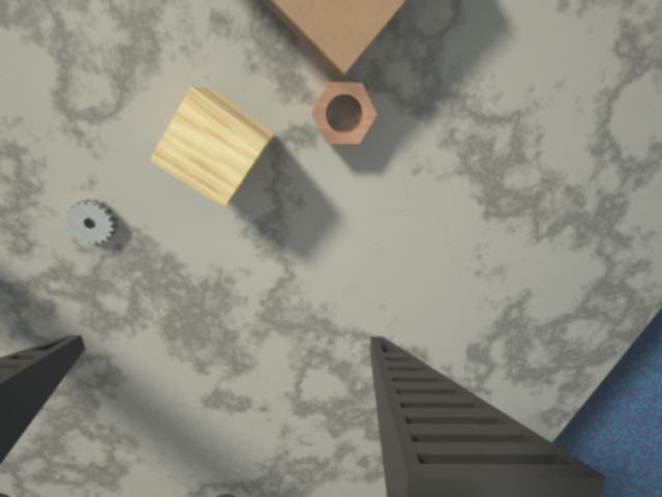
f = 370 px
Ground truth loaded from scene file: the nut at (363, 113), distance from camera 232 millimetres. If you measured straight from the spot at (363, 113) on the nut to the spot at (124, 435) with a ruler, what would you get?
362 millimetres.

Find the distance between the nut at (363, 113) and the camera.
232 millimetres.

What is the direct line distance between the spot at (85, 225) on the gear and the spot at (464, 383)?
347 millimetres.

